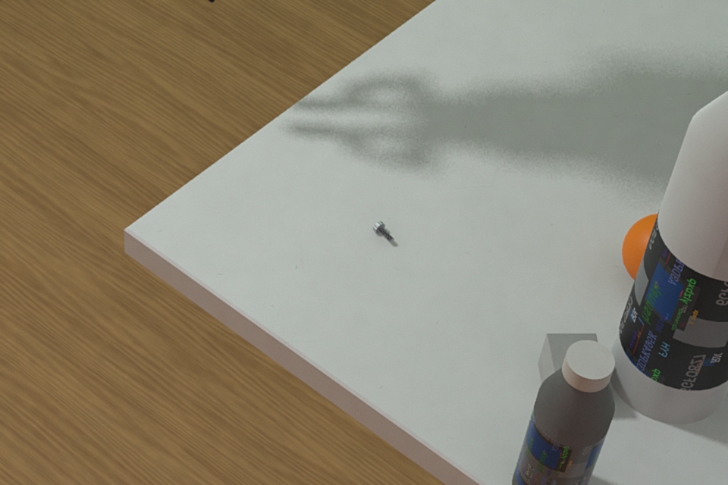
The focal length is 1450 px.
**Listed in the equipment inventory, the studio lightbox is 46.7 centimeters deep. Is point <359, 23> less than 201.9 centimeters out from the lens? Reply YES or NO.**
NO.

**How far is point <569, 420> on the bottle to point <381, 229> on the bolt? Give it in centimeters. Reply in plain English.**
The vector from point <569, 420> on the bottle to point <381, 229> on the bolt has a length of 28.4 centimeters.

